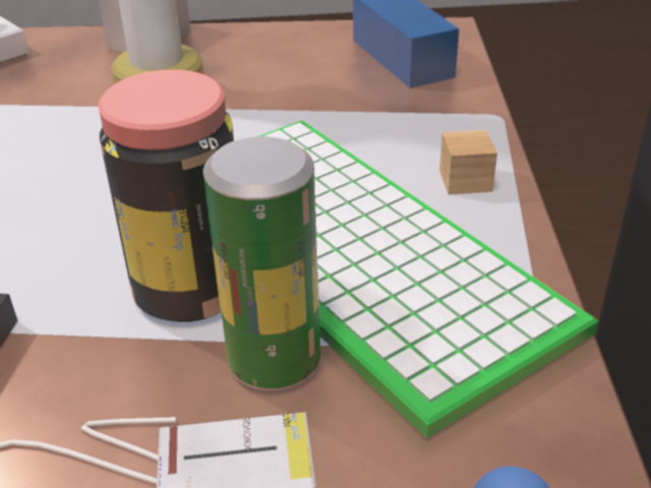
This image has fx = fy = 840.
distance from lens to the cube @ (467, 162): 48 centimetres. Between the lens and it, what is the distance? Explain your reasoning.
Depth ≈ 48.0 cm (your figure)
No estimate is needed, so the answer is 48.0 cm.
